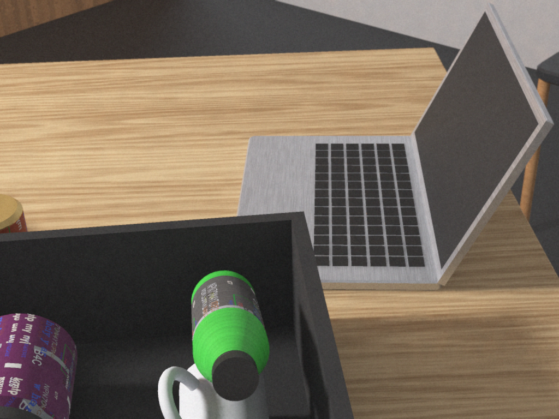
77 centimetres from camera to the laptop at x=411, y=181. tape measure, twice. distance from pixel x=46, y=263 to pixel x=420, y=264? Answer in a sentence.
I get 28 centimetres.
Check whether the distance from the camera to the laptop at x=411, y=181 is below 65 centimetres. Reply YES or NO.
NO.
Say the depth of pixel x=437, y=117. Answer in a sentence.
It's 79 centimetres away.
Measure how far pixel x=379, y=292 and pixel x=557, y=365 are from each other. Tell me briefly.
Straight line: 14 centimetres.
